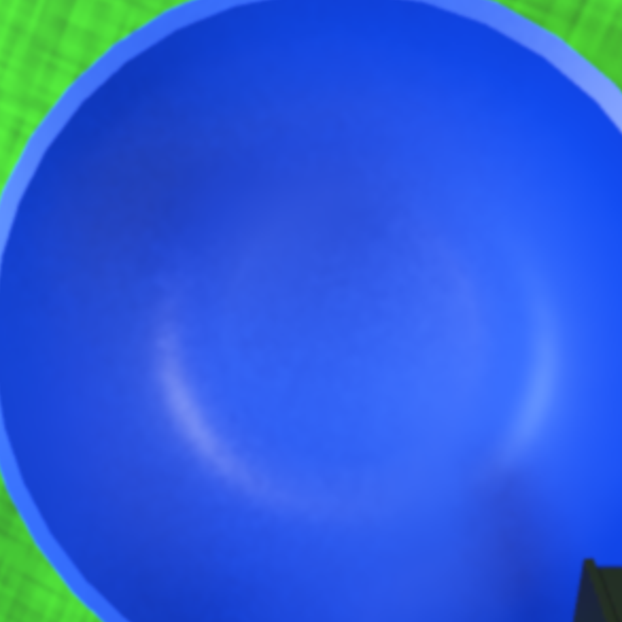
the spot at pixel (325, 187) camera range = 148 mm
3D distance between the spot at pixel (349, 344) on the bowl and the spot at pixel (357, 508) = 28 mm
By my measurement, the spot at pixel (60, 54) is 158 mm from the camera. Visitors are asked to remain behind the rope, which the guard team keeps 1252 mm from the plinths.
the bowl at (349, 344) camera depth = 150 mm
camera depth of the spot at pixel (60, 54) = 158 mm
